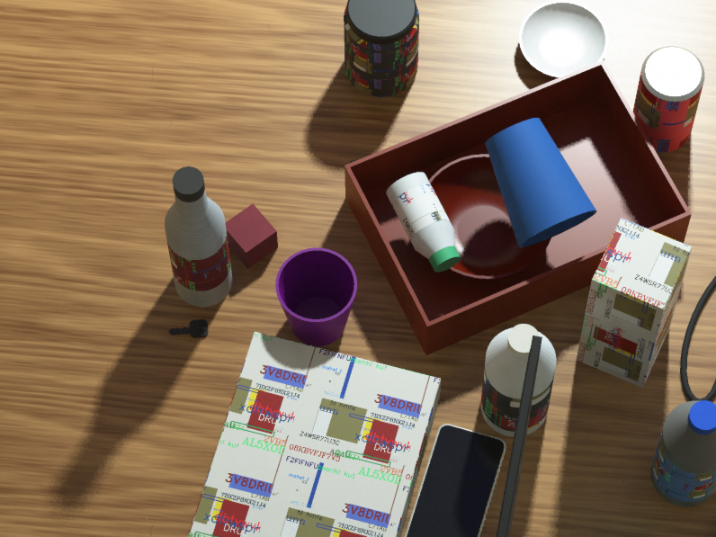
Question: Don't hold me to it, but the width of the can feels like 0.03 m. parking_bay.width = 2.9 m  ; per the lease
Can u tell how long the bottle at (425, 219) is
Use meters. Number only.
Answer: 0.1

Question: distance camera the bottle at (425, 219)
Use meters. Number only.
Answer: 2.45

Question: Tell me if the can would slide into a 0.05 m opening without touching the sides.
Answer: no

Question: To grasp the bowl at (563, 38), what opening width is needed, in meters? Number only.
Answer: 0.09

